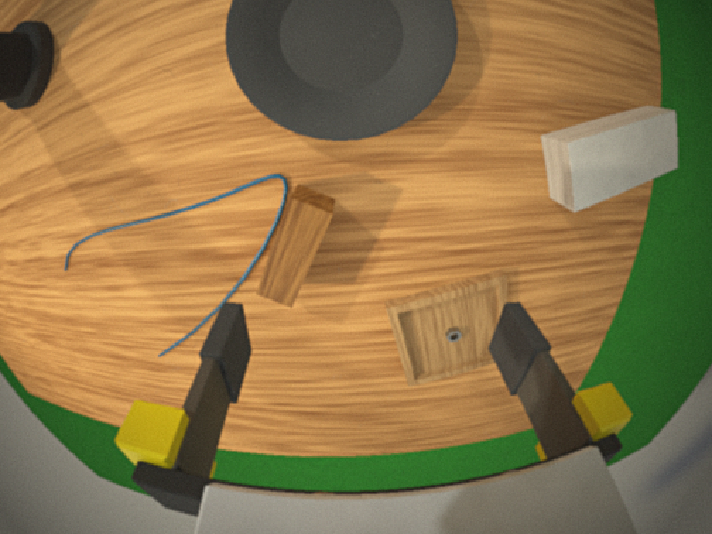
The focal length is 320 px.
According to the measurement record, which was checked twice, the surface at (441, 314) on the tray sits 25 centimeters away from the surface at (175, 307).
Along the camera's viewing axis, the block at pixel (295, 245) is 20 centimeters out.
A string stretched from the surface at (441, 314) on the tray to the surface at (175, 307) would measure 25 centimeters.
